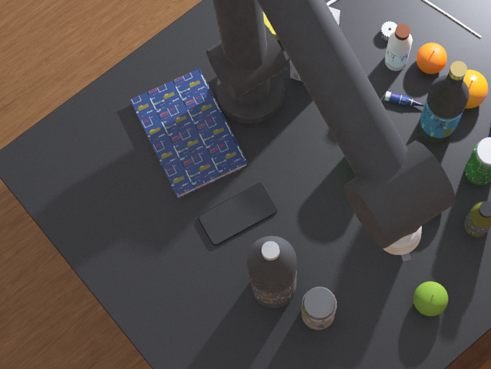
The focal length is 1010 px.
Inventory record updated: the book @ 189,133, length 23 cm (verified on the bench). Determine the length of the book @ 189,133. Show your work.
True span = 23.0 cm (from the question)
No estimate is needed, so the answer is 23.0 cm.
